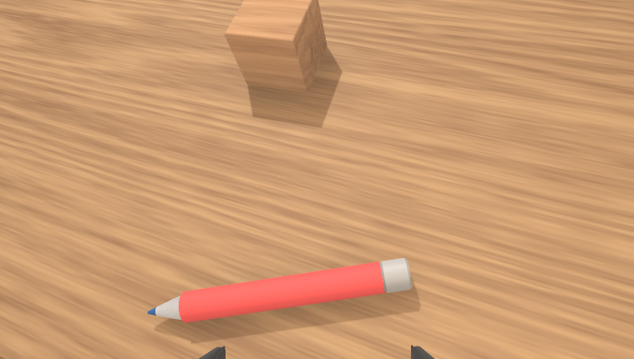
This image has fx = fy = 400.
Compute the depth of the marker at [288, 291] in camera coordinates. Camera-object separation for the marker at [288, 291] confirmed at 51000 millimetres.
That 51000 millimetres doesn't fit this picture. I'd estimate 185 millimetres.
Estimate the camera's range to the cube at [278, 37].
228 millimetres.
